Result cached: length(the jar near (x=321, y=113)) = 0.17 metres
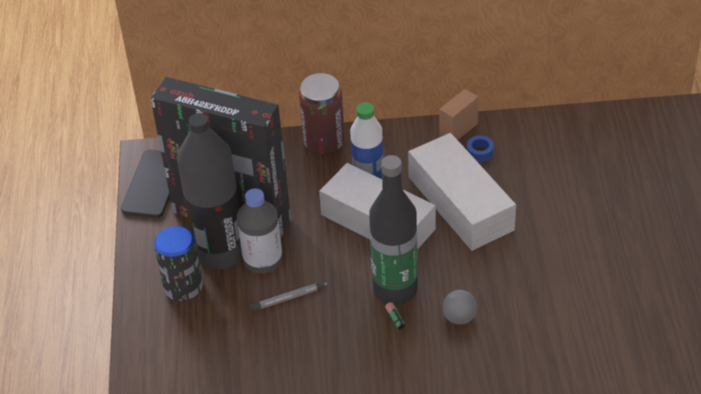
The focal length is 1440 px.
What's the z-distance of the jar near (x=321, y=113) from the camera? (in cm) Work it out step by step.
Real span ≈ 17.0 cm (as stated)
Edges: (318, 73), (325, 153)
Span in the image = √((325 - 318)² + (153 - 73)²) = 80 px
Depth = focal length × real span / span in the image = 1440 × 17.0 / 80 = 306.0 cm
